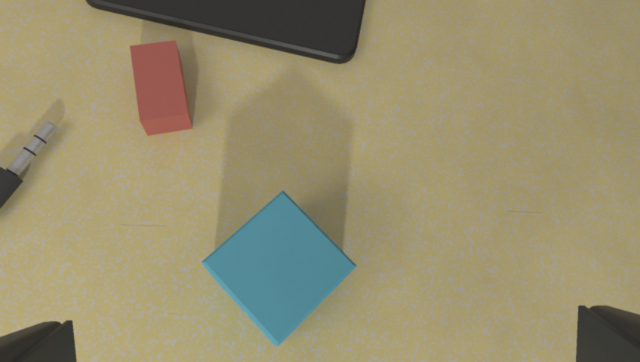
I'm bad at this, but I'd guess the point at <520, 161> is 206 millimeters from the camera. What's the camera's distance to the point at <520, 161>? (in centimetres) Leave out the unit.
26.5
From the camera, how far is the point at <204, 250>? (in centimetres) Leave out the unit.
22.9
